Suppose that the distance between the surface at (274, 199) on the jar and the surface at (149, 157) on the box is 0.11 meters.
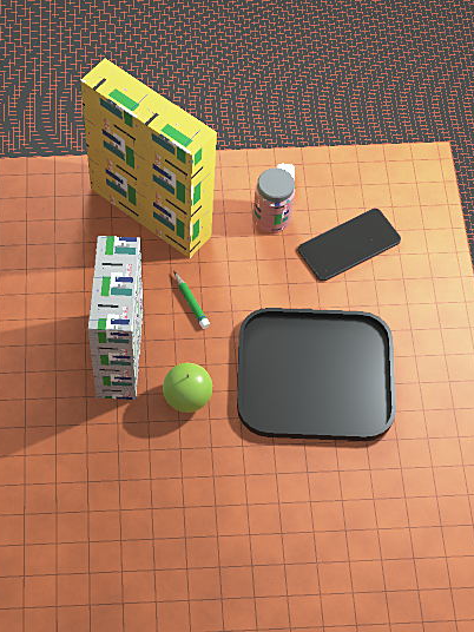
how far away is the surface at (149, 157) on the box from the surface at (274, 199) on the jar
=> 0.11 meters
